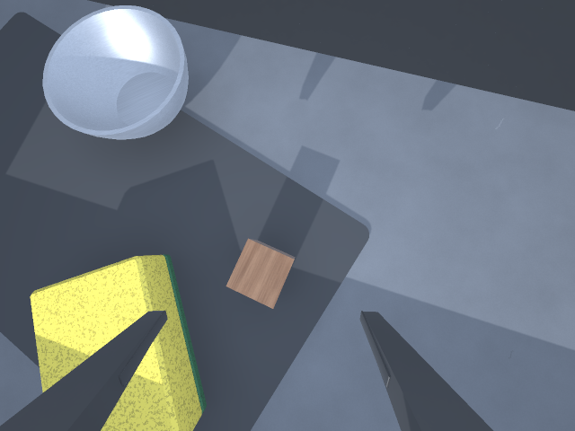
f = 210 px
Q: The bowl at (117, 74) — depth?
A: 17.6 cm
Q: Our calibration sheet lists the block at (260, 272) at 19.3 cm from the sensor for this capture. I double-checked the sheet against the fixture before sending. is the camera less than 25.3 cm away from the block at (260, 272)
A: yes
